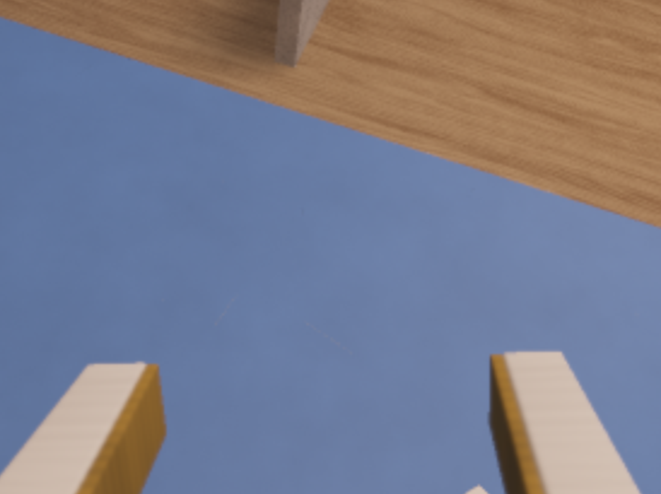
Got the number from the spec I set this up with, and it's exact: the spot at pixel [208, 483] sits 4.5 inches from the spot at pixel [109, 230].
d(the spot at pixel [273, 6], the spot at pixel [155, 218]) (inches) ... 39.3
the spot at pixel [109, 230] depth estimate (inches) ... 13.7
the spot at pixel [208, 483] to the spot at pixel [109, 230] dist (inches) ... 4.5
